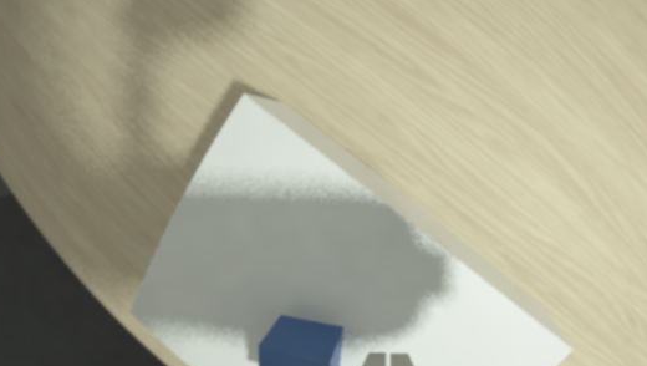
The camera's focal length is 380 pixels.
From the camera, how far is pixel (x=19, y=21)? Somewhere near 30.8 centimeters.
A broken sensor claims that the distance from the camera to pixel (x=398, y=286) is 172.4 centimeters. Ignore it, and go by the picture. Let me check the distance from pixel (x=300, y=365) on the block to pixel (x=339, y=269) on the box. 5.1 centimeters
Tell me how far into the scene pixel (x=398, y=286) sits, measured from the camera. 17.7 centimeters, roughly.
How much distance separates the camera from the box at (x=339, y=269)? Depth: 18.3 centimeters.
